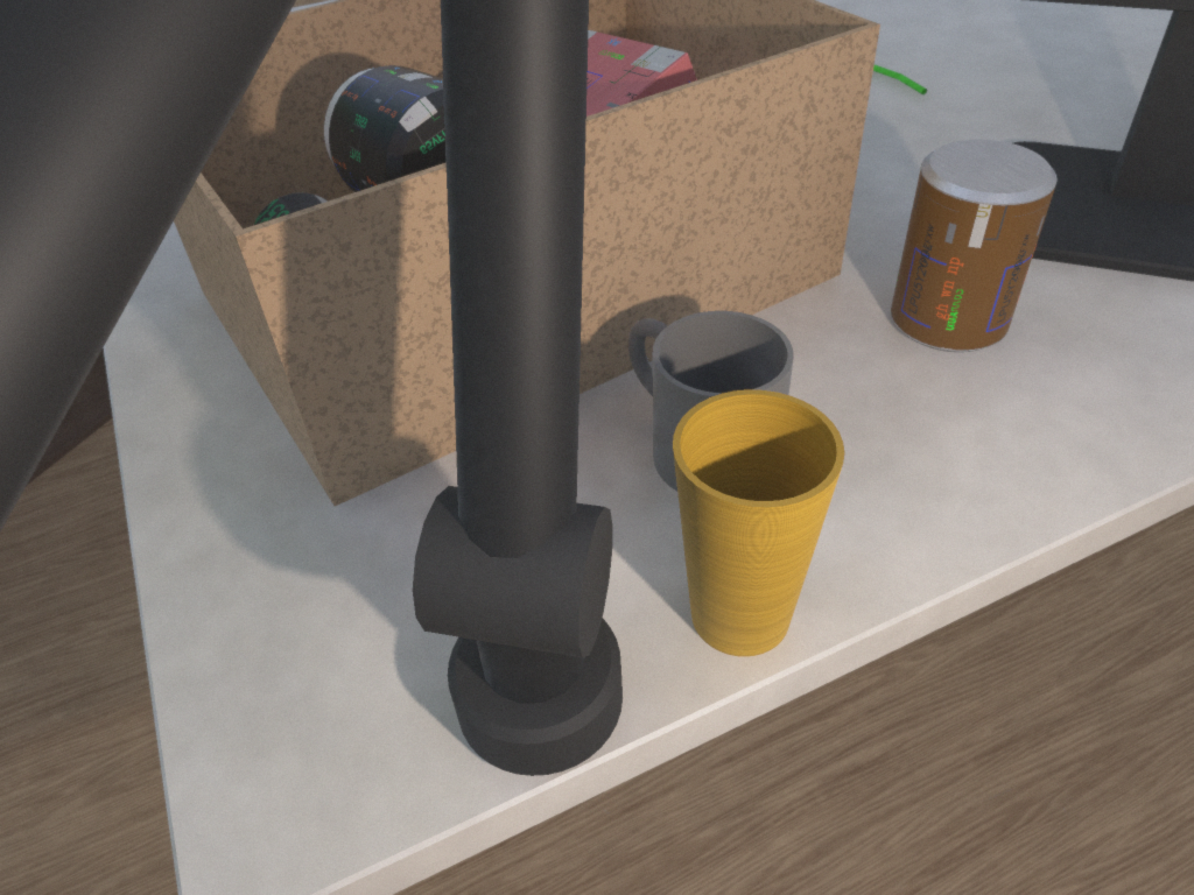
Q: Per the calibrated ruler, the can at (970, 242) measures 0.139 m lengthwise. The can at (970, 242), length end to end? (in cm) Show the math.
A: True size = 13.9 cm (your figure)
No estimate is needed, so the answer is 13.9 cm.
